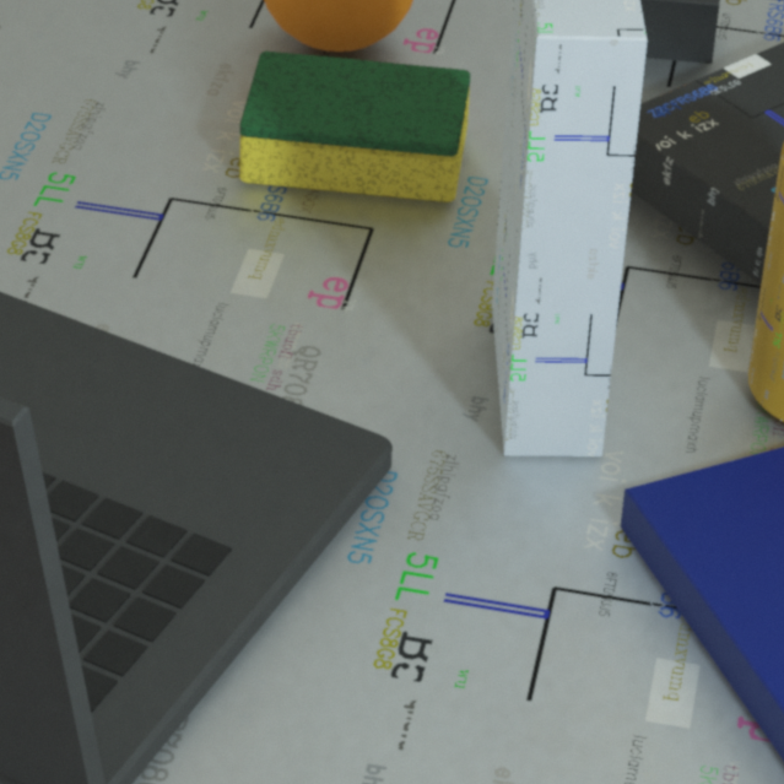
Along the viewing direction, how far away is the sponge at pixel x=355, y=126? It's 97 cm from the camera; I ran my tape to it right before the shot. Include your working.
Distance = 97.0 cm (as stated)
Answer: 97.0 cm
